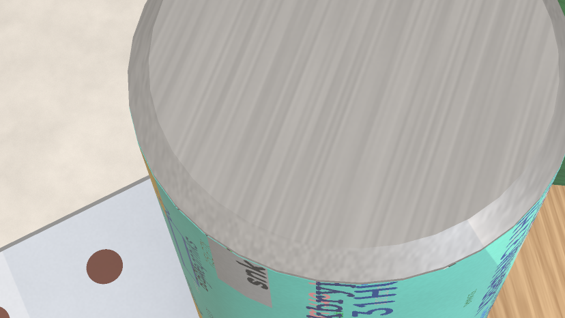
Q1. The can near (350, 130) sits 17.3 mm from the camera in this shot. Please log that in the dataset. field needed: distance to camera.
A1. About 17.3 centimeters, going by the photo. Is 17.3 mm a typo?

